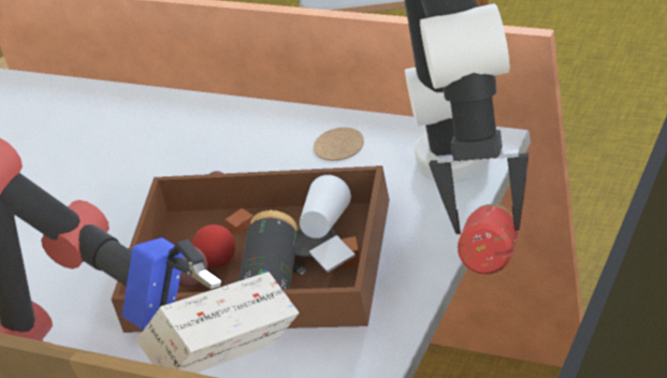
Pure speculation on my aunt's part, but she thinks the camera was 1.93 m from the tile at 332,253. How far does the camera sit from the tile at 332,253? 2.44 m
